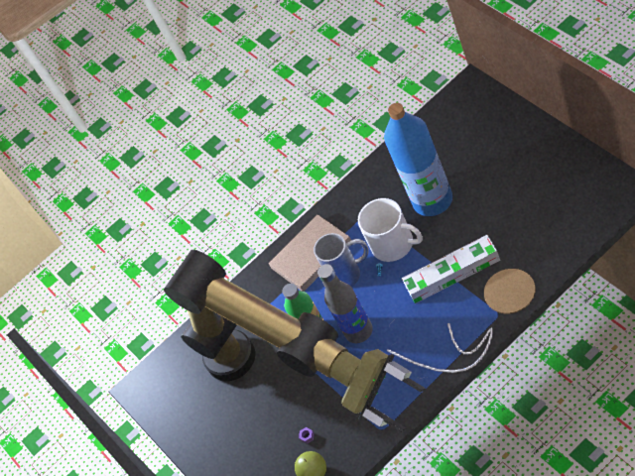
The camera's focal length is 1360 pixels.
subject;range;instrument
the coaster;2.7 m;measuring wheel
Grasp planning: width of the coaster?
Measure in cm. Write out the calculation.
Distance = 270.0 cm (from the question)
Endpoints: (484, 291), (534, 291)
Apparent span = 534 - 484 = 50 px
Real span = distance × apparent span / focal length = 270.0 × 50 / 1360 = 9.9 cm
